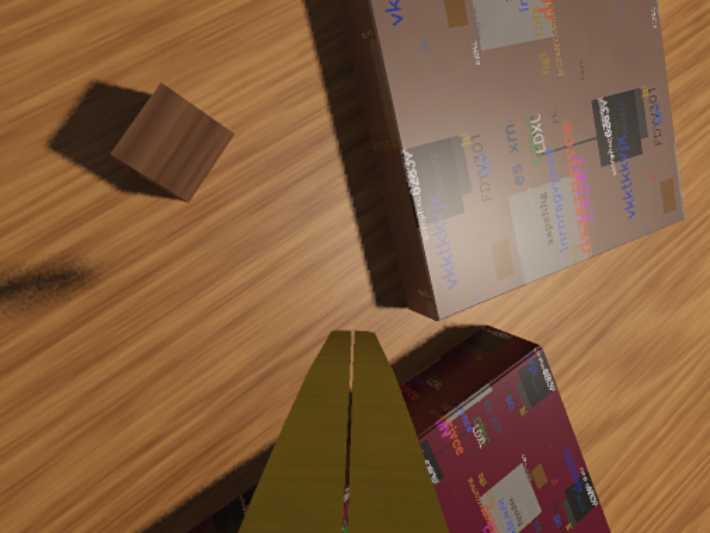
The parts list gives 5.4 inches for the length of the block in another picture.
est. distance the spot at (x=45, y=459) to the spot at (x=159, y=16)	6 inches
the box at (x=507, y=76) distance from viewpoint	8.3 inches
